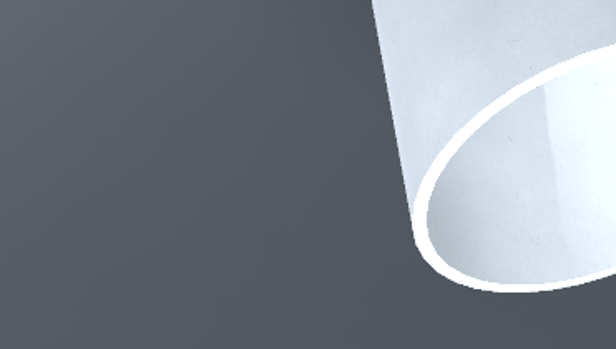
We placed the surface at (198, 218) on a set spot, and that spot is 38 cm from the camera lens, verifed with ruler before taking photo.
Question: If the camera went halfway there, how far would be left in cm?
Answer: 19 centimetres

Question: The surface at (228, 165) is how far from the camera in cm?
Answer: around 35.9 centimetres

